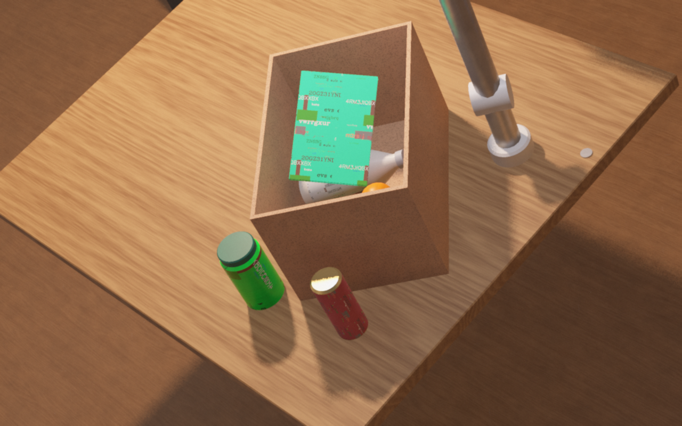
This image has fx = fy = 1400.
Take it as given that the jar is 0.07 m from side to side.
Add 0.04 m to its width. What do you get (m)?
0.11 m
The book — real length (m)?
0.19 m
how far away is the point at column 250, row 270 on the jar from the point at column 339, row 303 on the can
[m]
0.18 m
